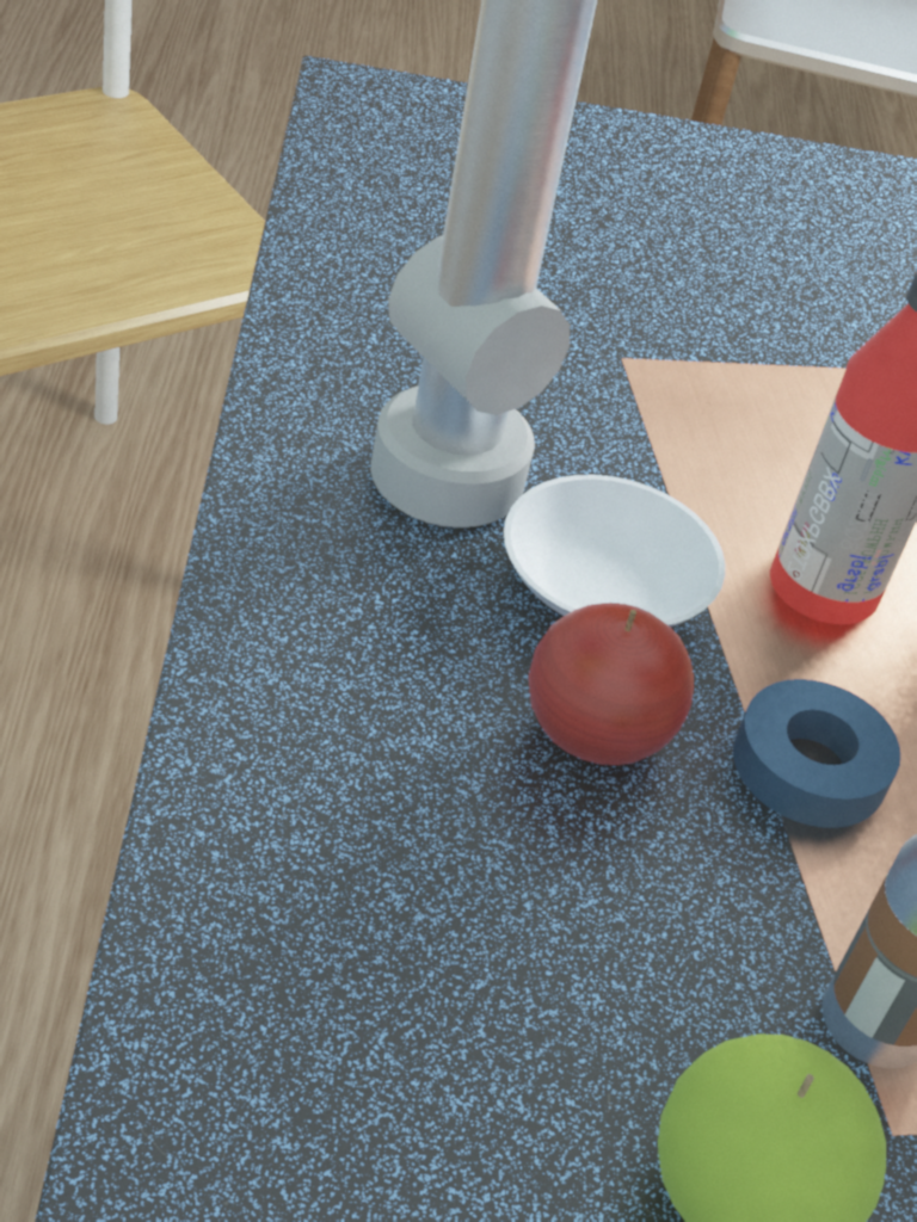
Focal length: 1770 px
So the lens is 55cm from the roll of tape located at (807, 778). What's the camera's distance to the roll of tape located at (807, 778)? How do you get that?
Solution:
Distance ≈ 55.0 cm (as stated)
So the depth is 55.0 cm.
